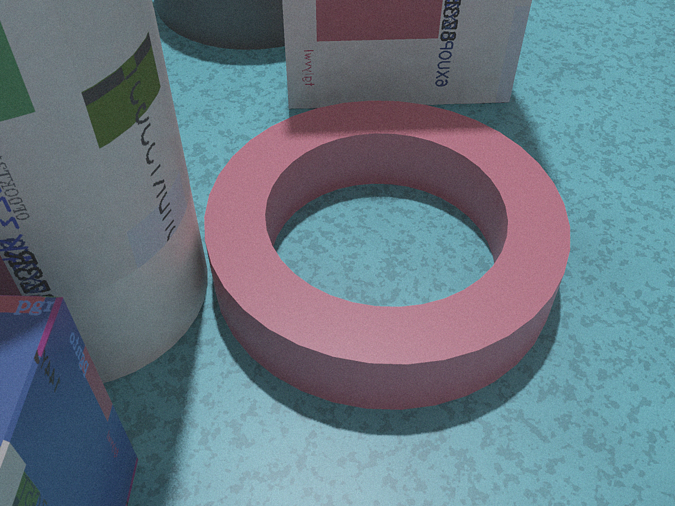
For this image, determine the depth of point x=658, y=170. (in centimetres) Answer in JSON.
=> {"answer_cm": 27.4}
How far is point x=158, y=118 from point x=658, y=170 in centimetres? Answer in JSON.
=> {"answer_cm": 19.4}
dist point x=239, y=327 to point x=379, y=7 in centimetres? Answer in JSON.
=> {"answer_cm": 13.2}
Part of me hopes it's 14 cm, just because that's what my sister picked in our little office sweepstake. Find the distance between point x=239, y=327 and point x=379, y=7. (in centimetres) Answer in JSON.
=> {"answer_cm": 13.2}
